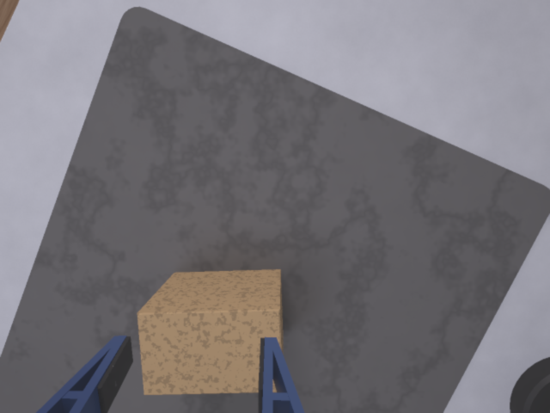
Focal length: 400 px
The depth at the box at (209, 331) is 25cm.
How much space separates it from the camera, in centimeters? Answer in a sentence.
Along the camera's viewing axis, the box at (209, 331) is 25cm out.

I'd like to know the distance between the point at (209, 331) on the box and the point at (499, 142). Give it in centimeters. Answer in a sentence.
The straight-line distance between the point at (209, 331) on the box and the point at (499, 142) is 26.6cm.

